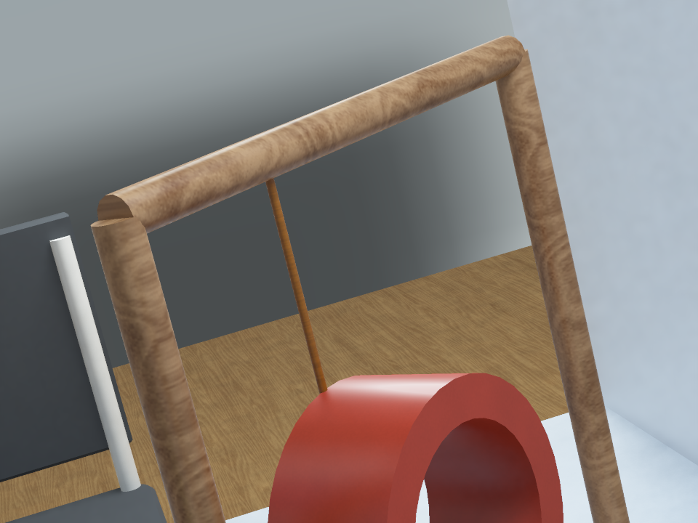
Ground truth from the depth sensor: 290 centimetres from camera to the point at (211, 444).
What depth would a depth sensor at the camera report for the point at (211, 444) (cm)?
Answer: 290 centimeters
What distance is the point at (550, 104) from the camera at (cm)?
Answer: 80.4 centimeters
